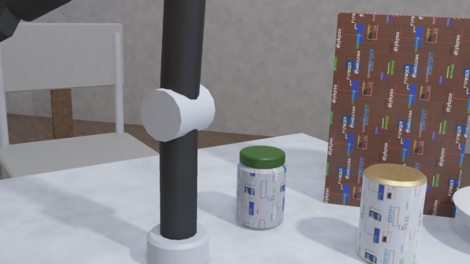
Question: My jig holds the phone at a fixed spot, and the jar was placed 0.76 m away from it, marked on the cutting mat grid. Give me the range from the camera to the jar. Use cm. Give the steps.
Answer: Distance = 76.0 cm (from the question)
Answer: 76.0 cm
